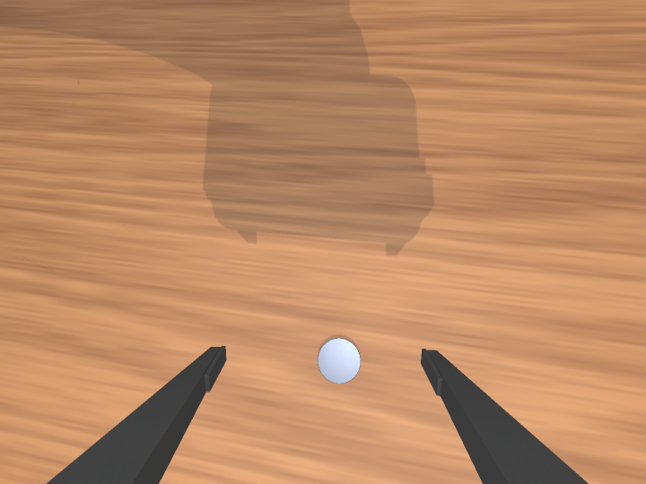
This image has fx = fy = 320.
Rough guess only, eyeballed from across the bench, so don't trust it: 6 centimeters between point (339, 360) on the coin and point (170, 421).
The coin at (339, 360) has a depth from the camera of 16 centimeters.
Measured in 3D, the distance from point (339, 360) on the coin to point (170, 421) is 10 centimeters.
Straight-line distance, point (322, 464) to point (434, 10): 28 centimeters.
